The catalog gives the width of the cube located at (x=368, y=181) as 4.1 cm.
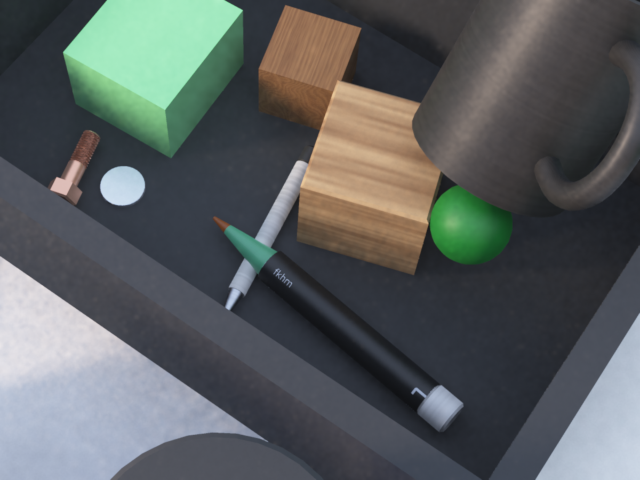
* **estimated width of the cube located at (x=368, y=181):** 4.1 cm
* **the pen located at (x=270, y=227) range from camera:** 42.3 cm
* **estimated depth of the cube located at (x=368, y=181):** 39.2 cm
